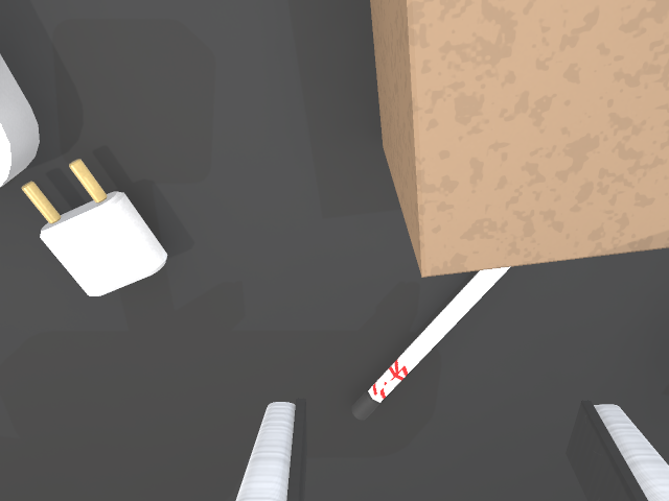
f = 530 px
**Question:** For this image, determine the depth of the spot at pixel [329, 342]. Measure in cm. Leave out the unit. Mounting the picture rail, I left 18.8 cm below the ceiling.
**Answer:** 22.3

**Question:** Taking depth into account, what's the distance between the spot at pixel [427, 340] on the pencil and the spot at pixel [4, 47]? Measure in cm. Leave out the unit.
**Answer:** 17.6

